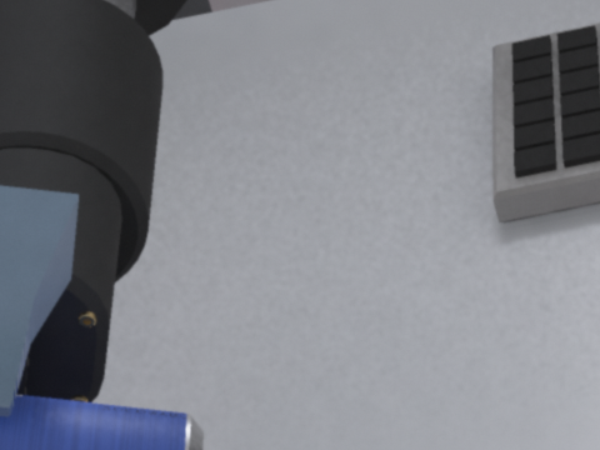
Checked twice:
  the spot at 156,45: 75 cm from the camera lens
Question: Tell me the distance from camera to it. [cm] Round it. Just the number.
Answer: 75

